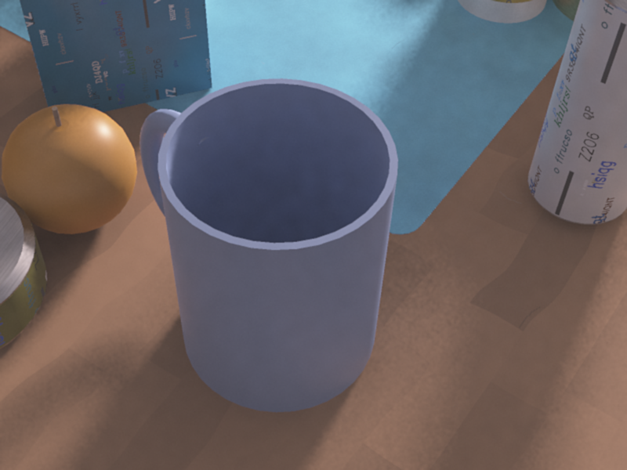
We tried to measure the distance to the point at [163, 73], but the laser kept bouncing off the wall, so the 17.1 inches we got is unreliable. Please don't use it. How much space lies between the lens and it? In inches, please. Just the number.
19.8
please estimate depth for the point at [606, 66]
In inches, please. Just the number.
15.3
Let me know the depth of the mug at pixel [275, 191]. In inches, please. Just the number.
16.1
